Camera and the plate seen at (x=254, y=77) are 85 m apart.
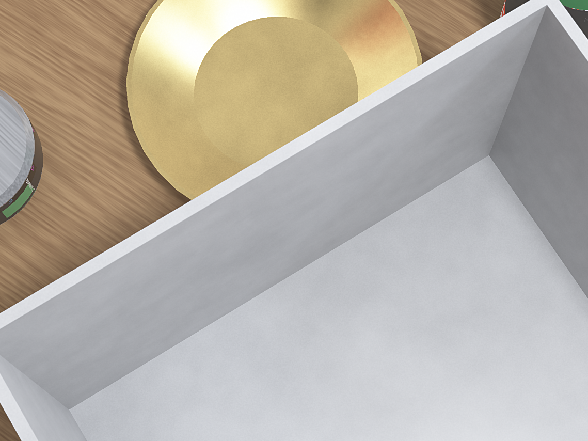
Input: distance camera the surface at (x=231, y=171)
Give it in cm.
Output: 82.7 cm
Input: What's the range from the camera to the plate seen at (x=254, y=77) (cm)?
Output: I think there's been a mix-up: it looks like 84.7 cm, not 85 m.
